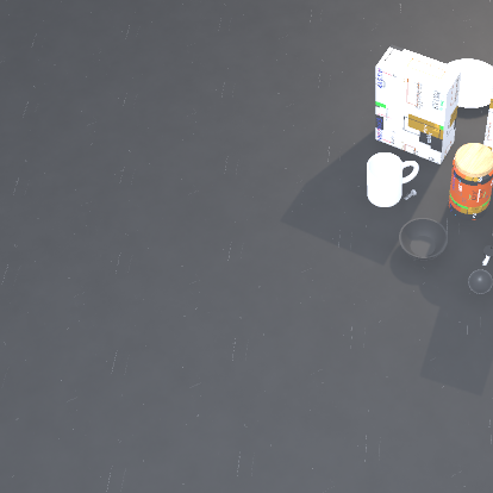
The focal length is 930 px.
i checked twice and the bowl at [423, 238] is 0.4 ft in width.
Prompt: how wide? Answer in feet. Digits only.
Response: 0.4

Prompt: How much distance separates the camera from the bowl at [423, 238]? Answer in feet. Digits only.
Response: 7.9

